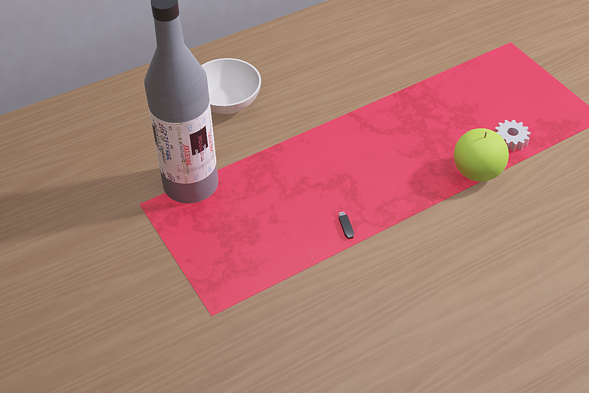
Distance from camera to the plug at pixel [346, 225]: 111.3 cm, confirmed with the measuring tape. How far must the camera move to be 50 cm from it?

61.3 cm

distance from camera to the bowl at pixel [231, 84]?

about 129.6 cm

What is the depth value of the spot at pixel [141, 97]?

about 128.8 cm

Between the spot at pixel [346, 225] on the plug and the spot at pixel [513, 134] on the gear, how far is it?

about 30 cm

